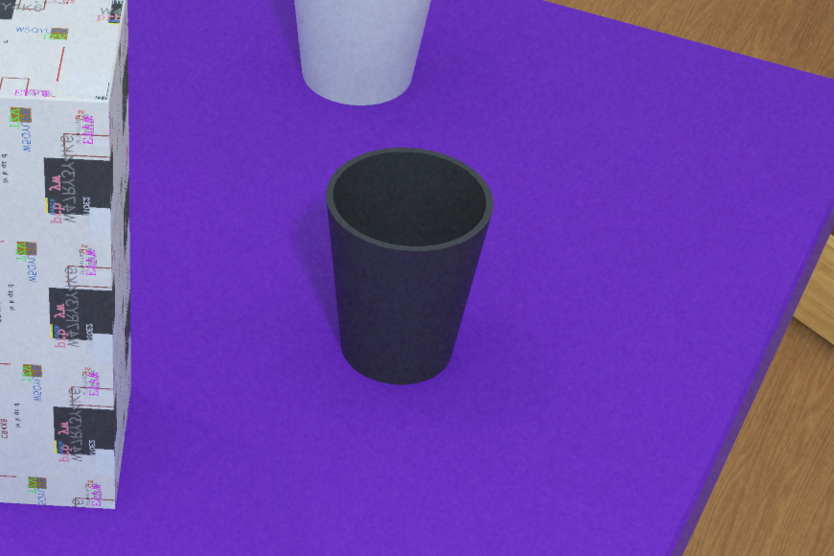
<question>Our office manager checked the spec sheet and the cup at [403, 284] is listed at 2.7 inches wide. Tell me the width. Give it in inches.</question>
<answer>2.7</answer>
